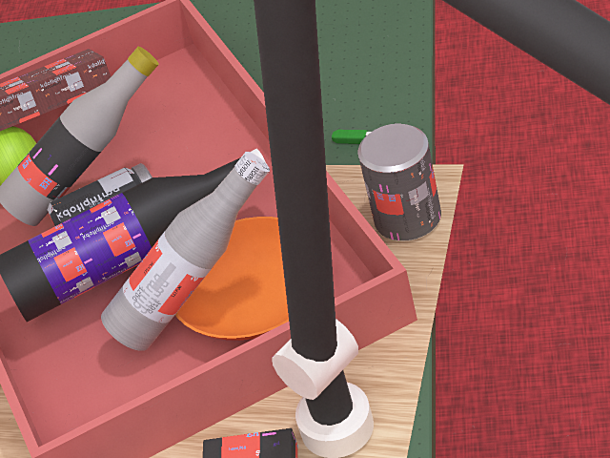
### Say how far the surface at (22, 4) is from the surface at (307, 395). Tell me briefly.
About 231.2cm apart.

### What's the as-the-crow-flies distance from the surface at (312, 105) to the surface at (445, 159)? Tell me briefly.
Looks like 171.5cm.

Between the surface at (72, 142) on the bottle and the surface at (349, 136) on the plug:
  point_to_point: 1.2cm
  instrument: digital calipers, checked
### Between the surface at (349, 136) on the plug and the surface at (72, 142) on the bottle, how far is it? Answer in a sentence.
About 32.1cm, going by the photo. Is 1.2cm a typo?

